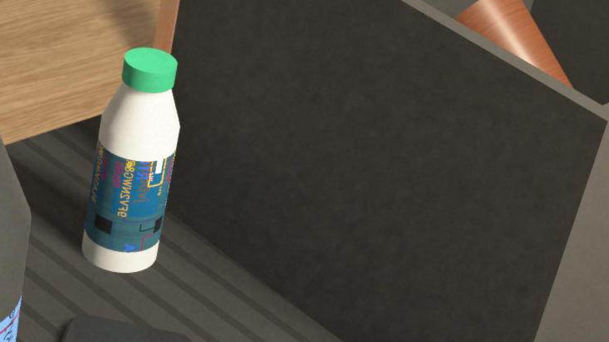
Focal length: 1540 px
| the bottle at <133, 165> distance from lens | 891 millimetres |
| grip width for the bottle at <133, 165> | 44 millimetres |
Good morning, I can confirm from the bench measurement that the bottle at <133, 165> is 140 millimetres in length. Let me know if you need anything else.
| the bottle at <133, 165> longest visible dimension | 140 millimetres |
